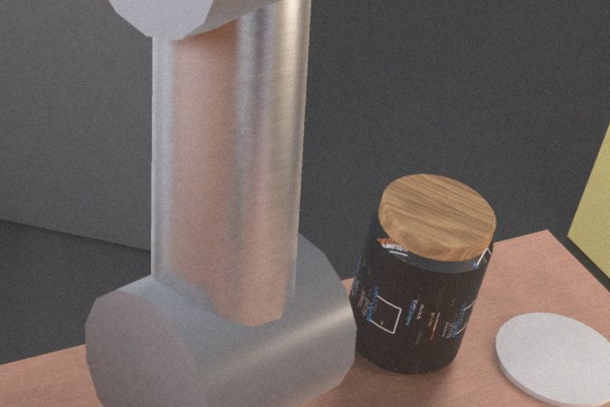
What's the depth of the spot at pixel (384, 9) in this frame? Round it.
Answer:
The camera is 277 cm from the spot at pixel (384, 9).
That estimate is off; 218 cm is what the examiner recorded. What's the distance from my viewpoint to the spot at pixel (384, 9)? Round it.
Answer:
It's 218 cm away.
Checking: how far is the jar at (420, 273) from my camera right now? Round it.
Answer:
Depth: 79 cm.
